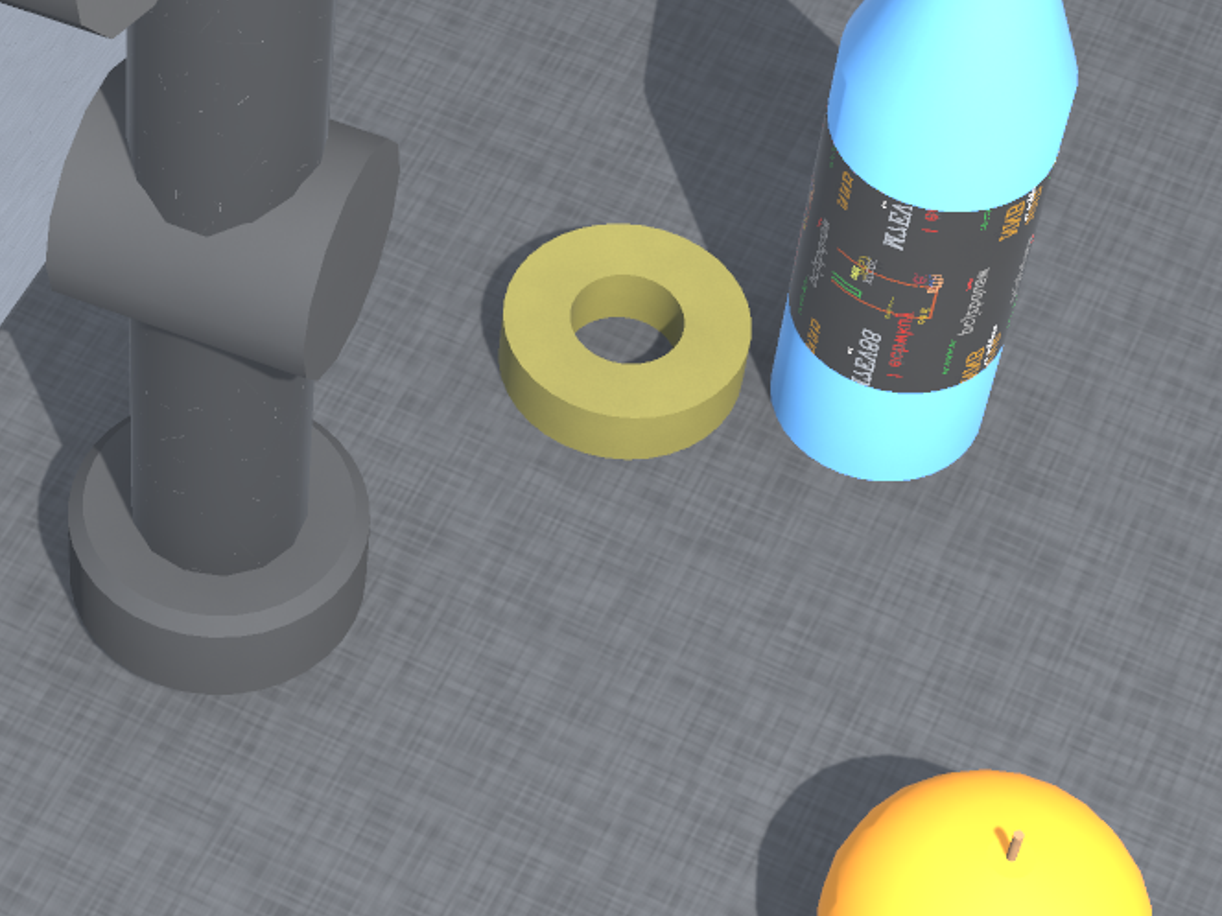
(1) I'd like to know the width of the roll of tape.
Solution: Approximately 68 mm.
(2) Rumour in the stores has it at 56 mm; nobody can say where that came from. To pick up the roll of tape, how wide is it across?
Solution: Approximately 68 mm.
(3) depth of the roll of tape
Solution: Approximately 1049 mm.
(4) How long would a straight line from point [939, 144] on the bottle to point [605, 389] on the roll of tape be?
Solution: Approximately 140 mm.
